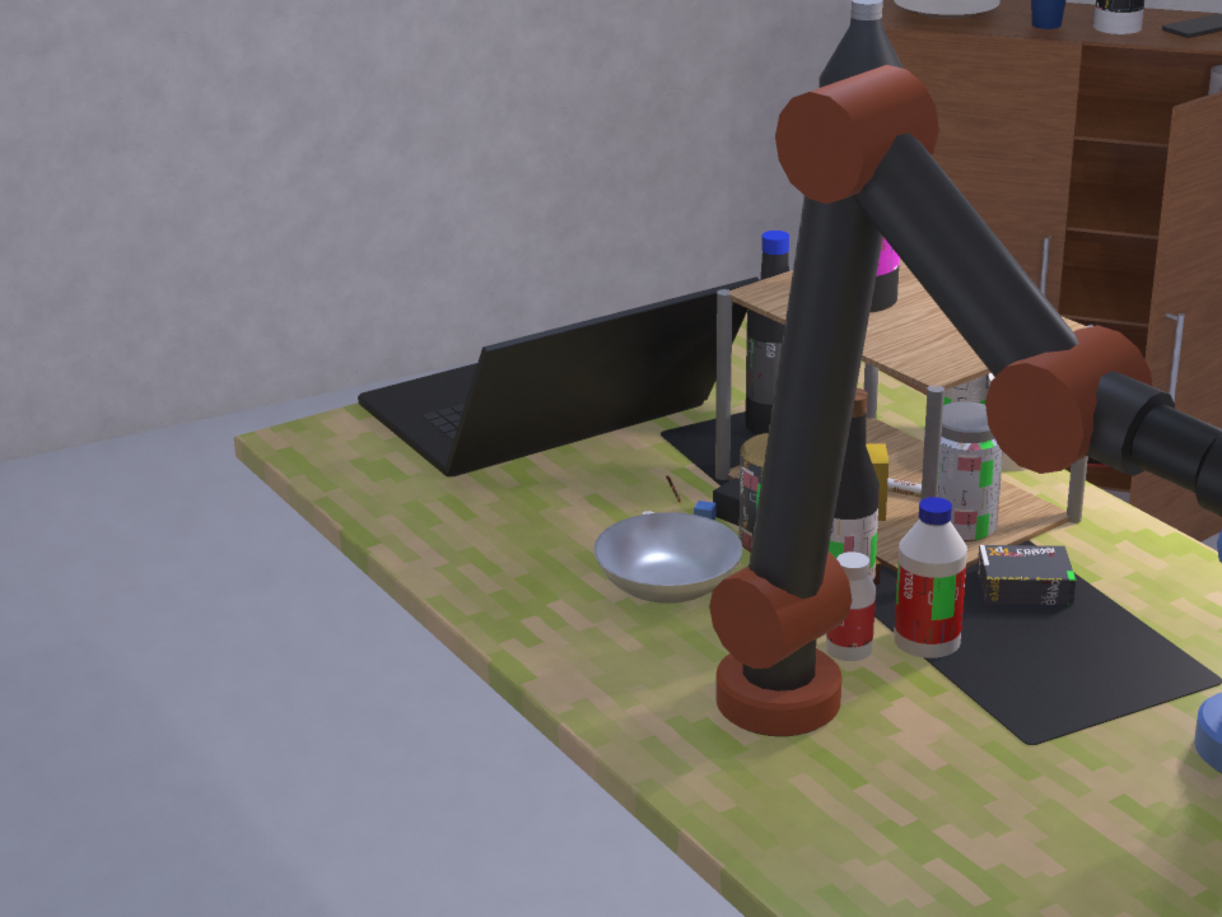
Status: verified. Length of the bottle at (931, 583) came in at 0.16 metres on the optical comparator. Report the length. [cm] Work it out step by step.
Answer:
Actual size ~ 16.0 cm, as given
There's nothing to calculate: the length is 16.0 cm.
